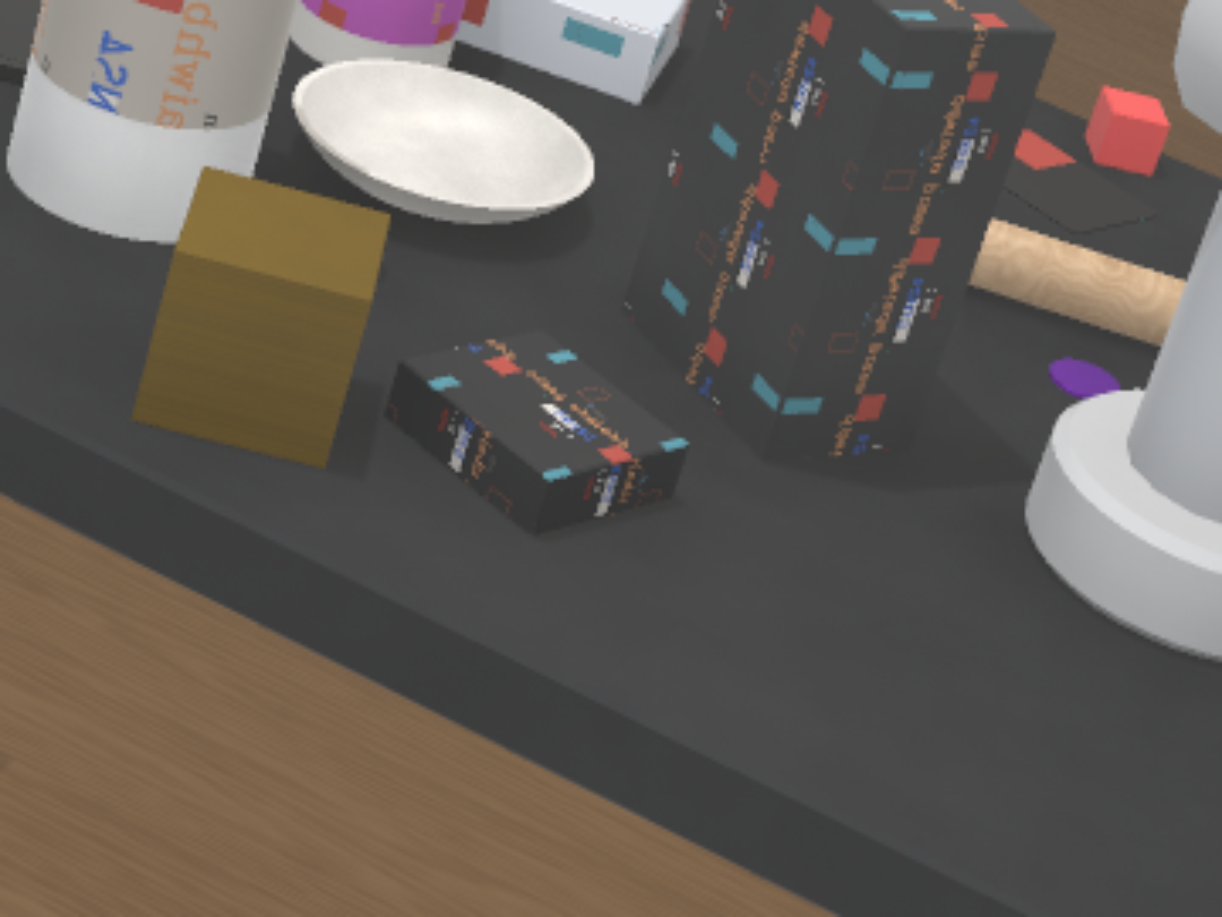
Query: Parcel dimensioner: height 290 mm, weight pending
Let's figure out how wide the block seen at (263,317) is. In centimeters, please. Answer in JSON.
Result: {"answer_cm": 5.6}
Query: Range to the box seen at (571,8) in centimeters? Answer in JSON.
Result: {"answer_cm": 132.6}
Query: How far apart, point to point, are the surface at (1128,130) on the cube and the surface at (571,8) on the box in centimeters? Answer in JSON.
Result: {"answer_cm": 23}
